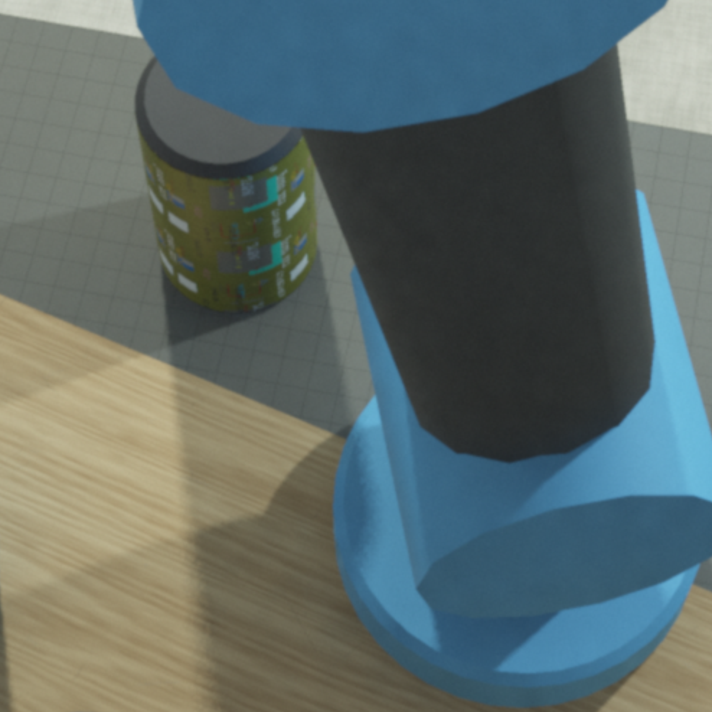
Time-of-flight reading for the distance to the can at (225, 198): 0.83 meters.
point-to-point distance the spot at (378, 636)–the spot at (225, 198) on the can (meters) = 0.17
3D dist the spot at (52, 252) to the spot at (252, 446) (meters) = 0.12
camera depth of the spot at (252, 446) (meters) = 0.9
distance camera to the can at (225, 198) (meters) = 0.83
